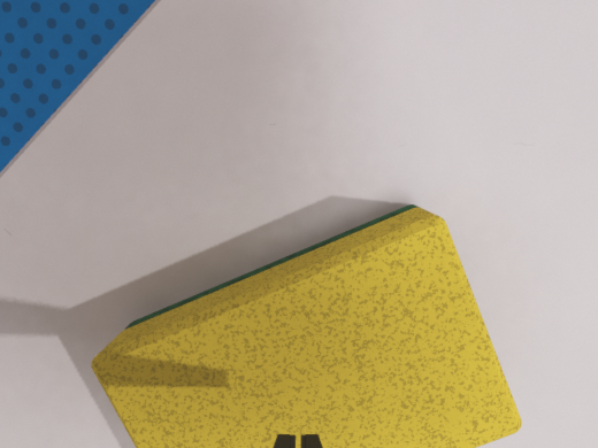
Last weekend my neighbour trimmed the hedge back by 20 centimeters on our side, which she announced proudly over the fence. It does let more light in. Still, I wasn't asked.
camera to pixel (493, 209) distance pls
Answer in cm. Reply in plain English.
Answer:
Looks like 13 centimeters.
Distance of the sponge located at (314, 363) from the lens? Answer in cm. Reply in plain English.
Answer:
It's roughly 11 centimeters from the lens.
